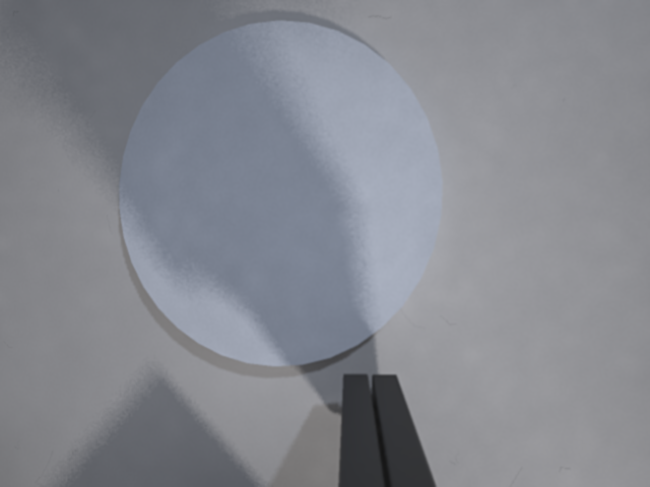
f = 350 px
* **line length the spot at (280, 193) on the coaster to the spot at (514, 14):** 7.5 centimetres
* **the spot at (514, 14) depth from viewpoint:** 8.8 centimetres
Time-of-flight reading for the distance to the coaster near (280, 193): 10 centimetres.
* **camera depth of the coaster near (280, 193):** 10 centimetres
